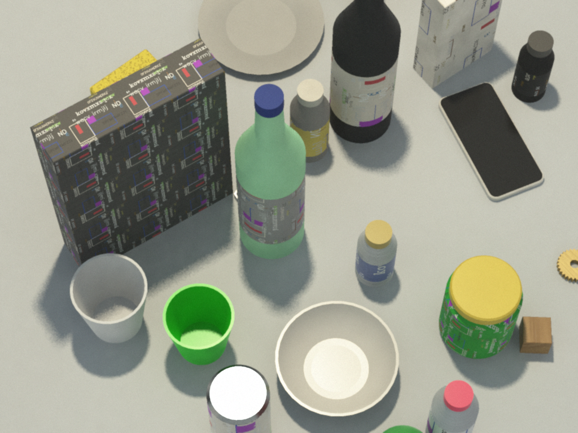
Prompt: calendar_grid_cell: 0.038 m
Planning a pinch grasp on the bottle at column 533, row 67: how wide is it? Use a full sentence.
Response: The span of the bottle at column 533, row 67 from edge to edge is 0.04 m.

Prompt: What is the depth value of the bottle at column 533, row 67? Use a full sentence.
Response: The distance from the camera to the bottle at column 533, row 67 is 1.82 m.

